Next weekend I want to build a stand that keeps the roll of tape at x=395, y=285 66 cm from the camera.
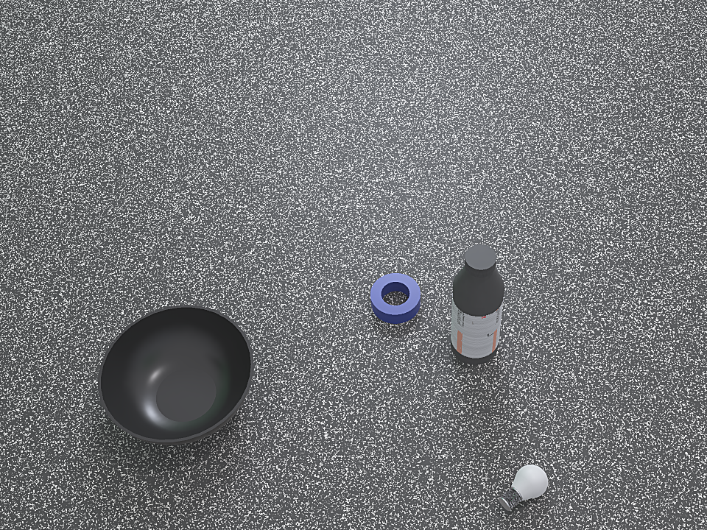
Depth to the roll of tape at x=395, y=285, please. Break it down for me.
Actual size ≈ 5.5 cm
Opposite edges: (370, 298), (420, 298)
Size in the image = 420 - 370 = 50 px
Focal length ≈ 990 px
Depth = focal length × actual size / size in the image = 990 × 5.5 / 50 = 108.9 cm
